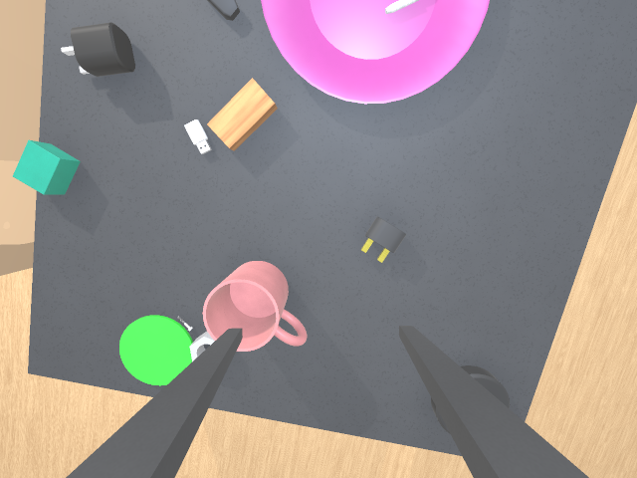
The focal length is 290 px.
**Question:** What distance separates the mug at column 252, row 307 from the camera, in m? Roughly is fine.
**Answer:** 0.36 m

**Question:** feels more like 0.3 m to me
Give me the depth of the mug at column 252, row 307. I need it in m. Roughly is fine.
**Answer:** 0.36 m

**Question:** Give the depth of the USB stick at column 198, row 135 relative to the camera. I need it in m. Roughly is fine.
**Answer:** 0.32 m

